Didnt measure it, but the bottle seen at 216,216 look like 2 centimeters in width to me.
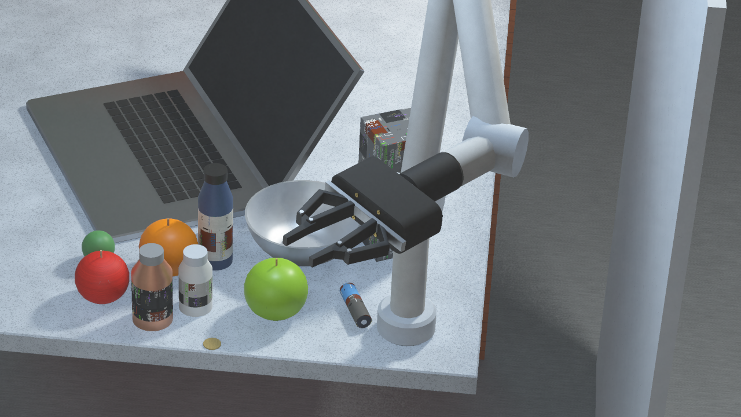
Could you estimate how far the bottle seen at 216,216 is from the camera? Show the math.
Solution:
Actual size: about 4.3 cm
Opposite edges: (198, 216), (232, 216)
Size in the image = 232 - 198 = 34 px
Focal length: about 2230 px
Depth = focal length * actual size / size in the image = 2230 * 4.3 / 34 = 282.0 cm
